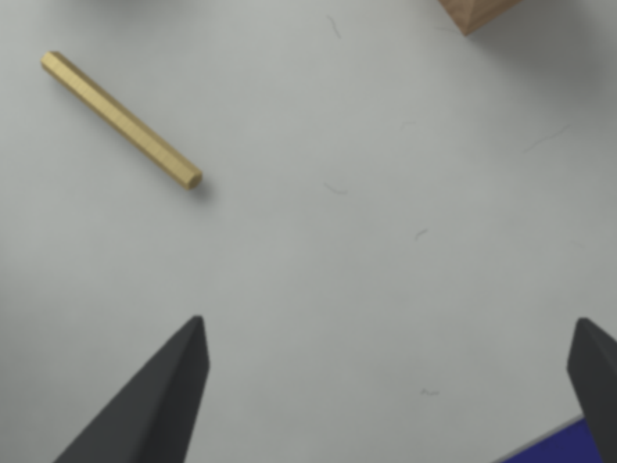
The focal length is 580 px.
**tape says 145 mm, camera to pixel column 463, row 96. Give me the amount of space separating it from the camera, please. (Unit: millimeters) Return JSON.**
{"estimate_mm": 145}

